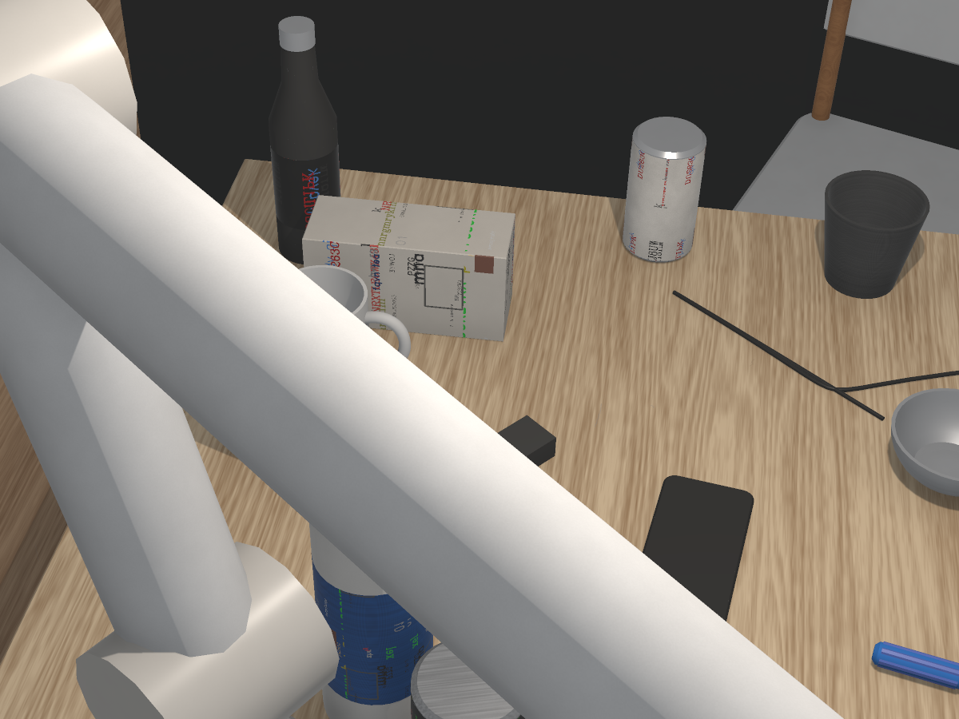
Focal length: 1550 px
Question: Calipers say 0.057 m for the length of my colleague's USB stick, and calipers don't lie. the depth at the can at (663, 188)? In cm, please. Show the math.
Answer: True size ≈ 13.4 cm
Edges: (657, 262), (671, 117)
Size in the image = √((671 - 657)² + (262 - 117)²) = 146 px
Depth = focal length · true size / size in the image = 1550 · 13.4 / 146 = 142.3 cm
